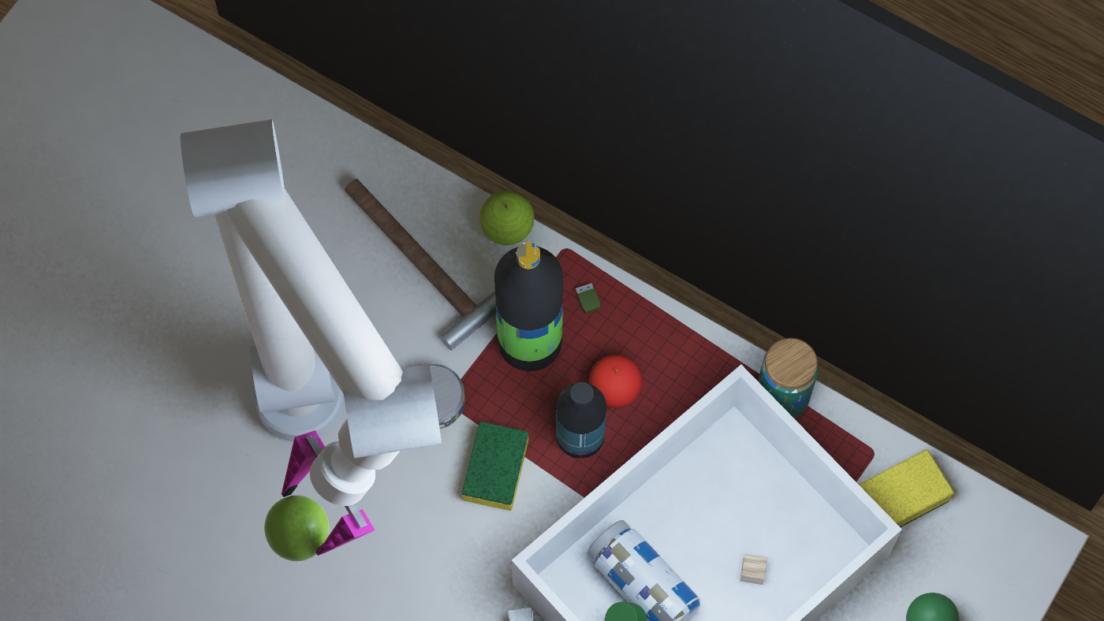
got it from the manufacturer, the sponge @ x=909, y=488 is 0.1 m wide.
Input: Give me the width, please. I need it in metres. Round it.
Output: 0.1 m
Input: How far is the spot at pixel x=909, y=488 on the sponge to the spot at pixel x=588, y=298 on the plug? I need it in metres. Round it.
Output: Around 0.5 m
